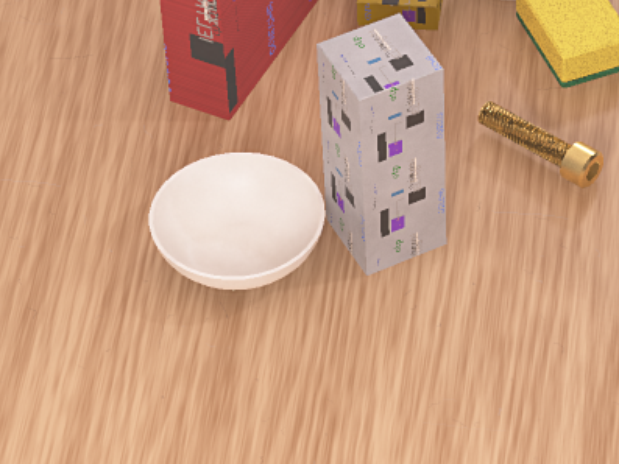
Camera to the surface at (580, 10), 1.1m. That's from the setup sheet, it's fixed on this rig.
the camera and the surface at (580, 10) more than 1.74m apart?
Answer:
no
